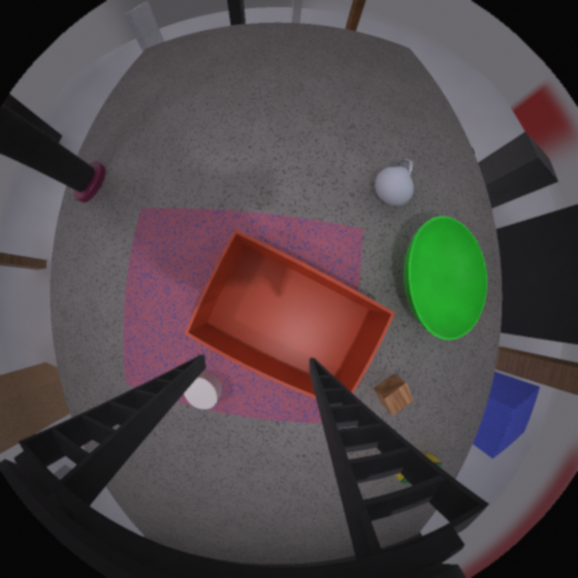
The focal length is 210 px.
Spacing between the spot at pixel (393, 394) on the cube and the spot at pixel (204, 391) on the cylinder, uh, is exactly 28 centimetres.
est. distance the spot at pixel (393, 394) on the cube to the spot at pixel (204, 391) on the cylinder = 28 centimetres
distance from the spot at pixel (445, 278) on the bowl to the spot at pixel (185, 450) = 58.6 centimetres
